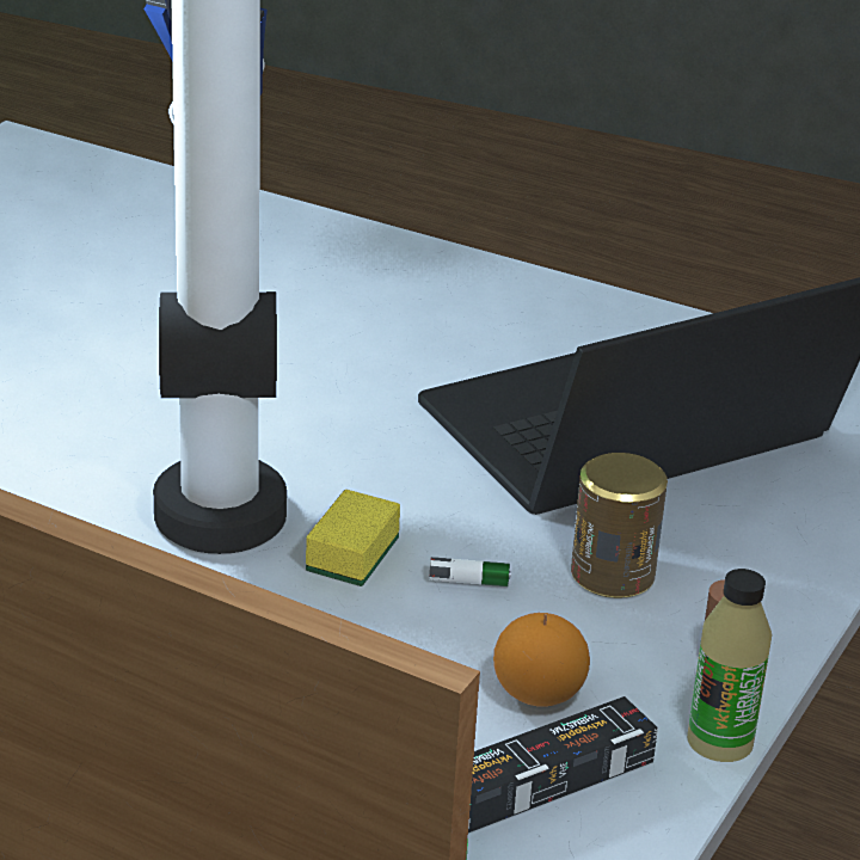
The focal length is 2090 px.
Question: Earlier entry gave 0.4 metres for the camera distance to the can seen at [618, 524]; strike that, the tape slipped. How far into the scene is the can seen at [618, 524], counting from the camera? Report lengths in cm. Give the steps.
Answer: Real size ≈ 12.7 cm
Endpoints: (609, 596), (627, 452)
Size in pixels = √((627 - 609)² + (596 - 452)²) = 145 px
Distance = focal length · real size / size in pixels = 2090 · 12.7 / 145 = 183.1 cm
